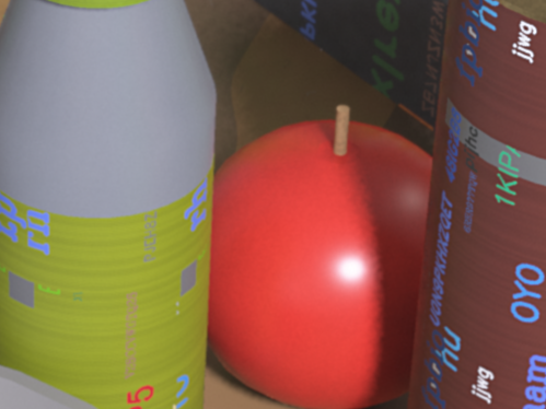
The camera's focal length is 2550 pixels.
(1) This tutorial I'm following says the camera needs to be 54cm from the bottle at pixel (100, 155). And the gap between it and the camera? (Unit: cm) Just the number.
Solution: 44.2
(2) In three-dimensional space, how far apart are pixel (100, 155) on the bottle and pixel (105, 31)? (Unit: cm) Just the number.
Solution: 2.2
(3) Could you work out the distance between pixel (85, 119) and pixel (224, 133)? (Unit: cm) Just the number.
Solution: 17.3
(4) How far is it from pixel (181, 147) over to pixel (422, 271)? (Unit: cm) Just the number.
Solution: 5.1
